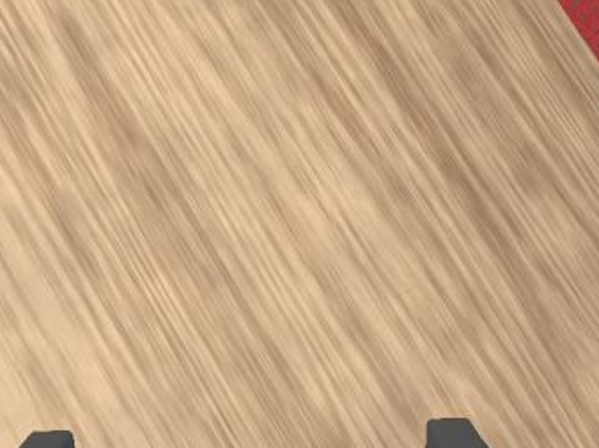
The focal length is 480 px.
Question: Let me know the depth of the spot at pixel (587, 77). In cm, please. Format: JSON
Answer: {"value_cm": 47.7}

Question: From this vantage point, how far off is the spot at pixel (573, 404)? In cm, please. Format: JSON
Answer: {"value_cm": 39.5}

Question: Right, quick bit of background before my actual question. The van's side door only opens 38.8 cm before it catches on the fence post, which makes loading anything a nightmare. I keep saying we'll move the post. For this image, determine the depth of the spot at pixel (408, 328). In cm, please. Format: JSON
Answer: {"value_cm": 37.3}

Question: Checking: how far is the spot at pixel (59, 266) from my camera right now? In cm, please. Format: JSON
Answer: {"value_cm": 31.9}

